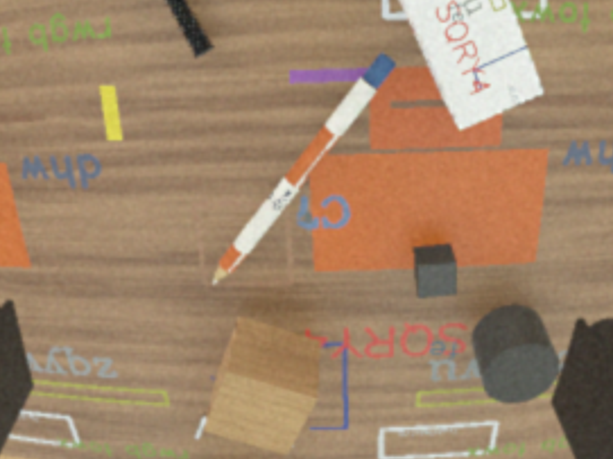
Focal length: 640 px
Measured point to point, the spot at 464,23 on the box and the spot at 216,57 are 107mm apart.
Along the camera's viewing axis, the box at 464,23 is 207mm out.
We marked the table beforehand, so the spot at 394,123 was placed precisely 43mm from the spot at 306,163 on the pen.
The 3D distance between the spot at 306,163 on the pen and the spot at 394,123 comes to 43mm.
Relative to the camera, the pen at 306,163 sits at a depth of 278mm.
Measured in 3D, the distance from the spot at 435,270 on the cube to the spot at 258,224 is 84mm.
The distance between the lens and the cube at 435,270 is 290mm.
